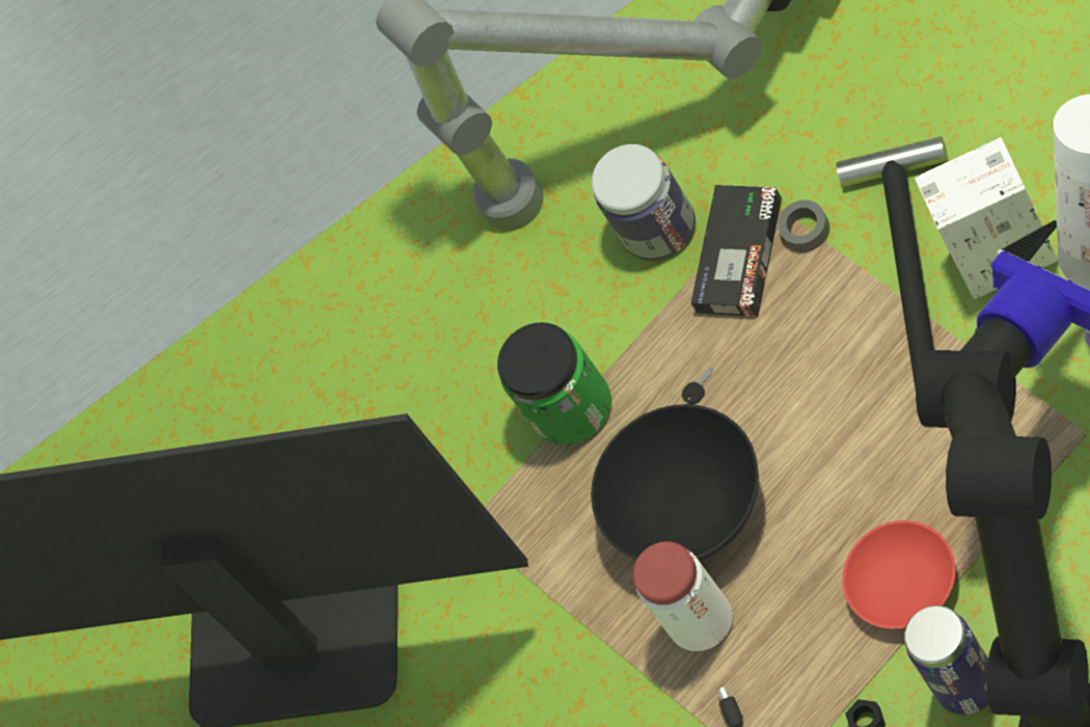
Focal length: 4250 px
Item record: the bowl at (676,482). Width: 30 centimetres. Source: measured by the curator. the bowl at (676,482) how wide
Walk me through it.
Real size = 30.0 cm, as given
Answer: 30.0 cm
